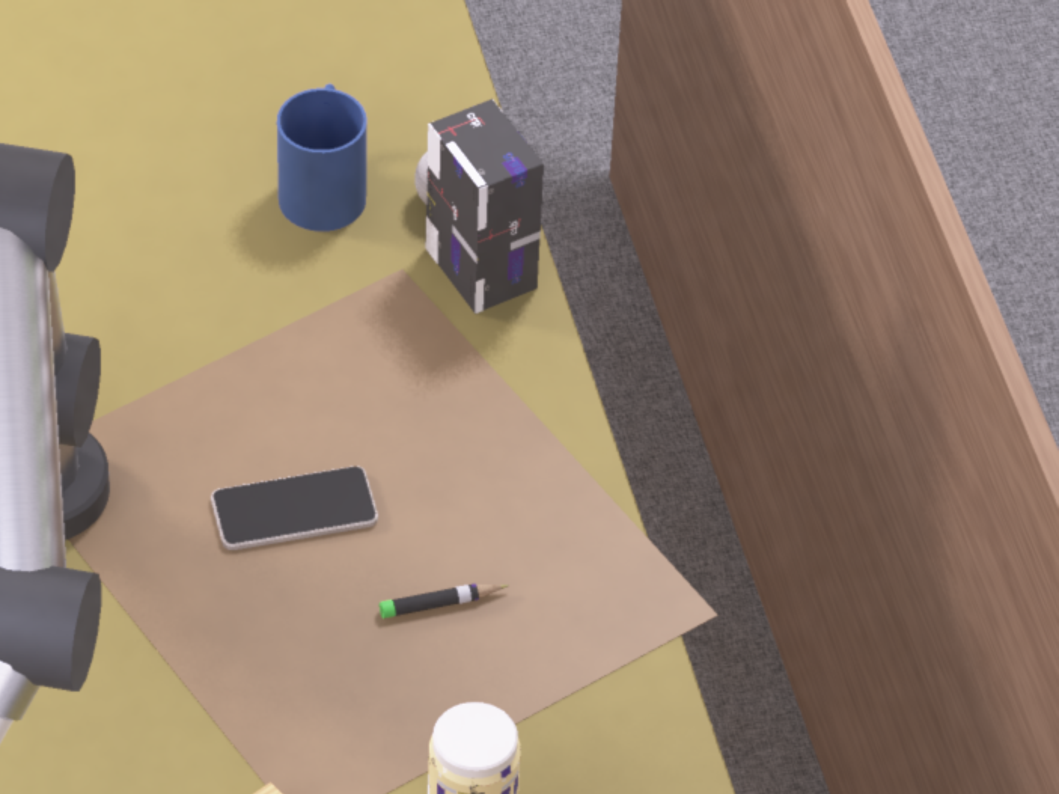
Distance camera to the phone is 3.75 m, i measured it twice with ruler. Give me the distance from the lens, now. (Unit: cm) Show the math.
Depth: about 375.0 cm (from the question)
So the depth is 375.0 cm.
